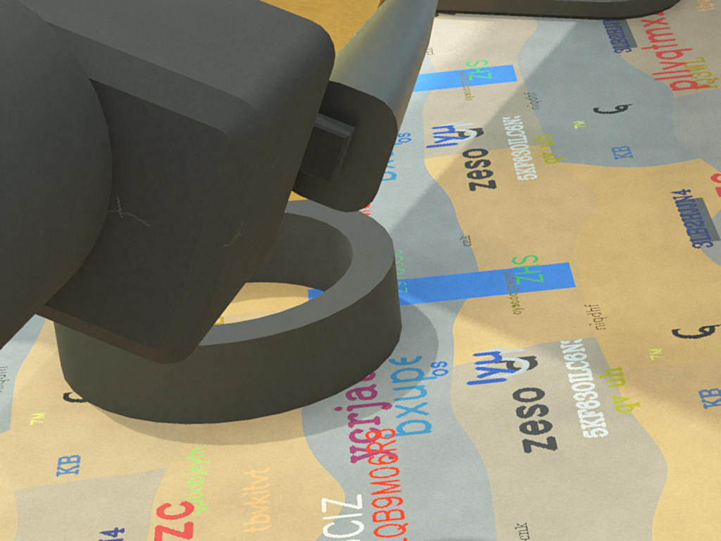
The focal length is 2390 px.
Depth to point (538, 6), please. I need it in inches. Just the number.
36

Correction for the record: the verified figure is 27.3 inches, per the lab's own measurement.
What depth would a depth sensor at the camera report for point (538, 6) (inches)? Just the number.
27.3

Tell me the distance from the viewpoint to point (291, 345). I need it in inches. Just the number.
19.2

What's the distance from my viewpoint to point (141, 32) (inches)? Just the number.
11

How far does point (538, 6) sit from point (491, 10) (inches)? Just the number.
0.6

